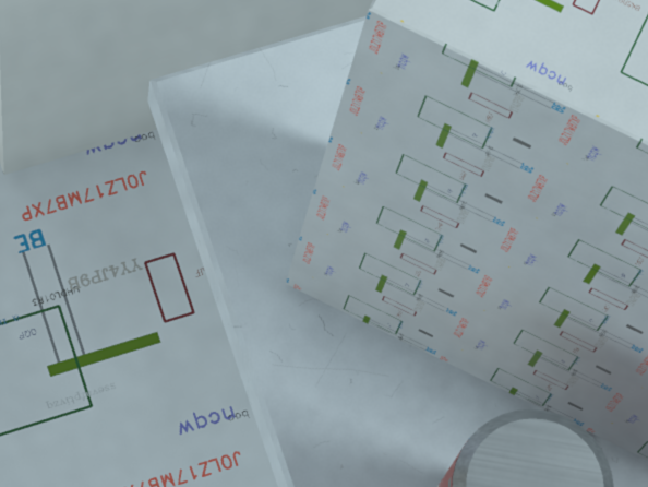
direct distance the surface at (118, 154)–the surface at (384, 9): 1040 millimeters
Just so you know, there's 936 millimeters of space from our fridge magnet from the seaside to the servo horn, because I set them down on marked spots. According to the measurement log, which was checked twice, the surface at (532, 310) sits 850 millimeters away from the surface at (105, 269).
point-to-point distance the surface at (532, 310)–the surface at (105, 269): 850 millimeters
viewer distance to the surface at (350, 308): 1174 millimeters
